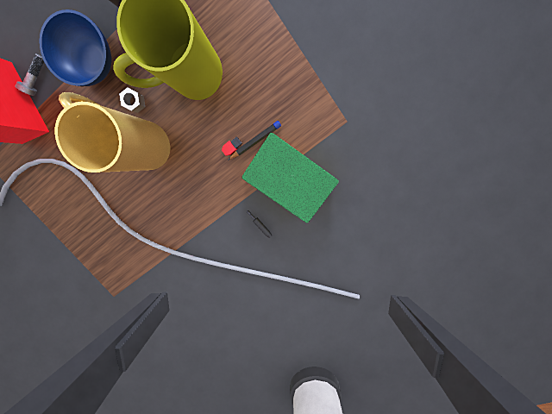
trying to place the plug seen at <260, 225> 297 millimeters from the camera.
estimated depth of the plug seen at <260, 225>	330 millimeters
